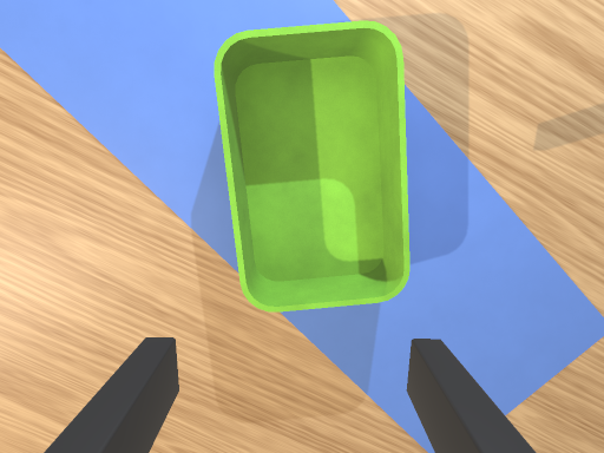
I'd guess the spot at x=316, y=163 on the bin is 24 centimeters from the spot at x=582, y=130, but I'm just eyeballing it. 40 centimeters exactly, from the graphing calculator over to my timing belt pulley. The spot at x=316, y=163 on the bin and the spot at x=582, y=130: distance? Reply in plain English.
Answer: That's roughly 25 centimeters.
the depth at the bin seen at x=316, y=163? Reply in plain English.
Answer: About 31 centimeters from the camera.
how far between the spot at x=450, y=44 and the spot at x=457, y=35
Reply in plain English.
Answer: About 1 centimeter.
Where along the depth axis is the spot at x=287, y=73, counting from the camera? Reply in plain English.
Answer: That's 30 centimeters.
